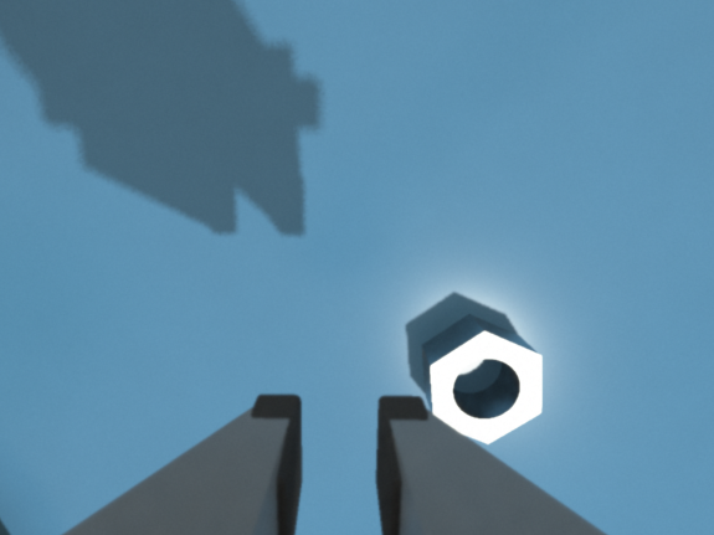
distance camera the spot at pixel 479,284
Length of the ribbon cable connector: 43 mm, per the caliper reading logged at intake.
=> I'd estimate 169 mm.
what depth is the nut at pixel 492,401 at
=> 168 mm, roughly.
